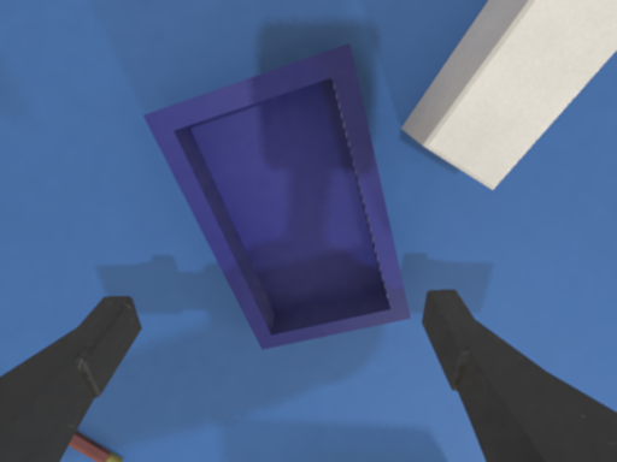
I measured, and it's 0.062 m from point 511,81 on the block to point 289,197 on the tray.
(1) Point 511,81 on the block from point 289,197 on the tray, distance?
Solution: 0.062 m
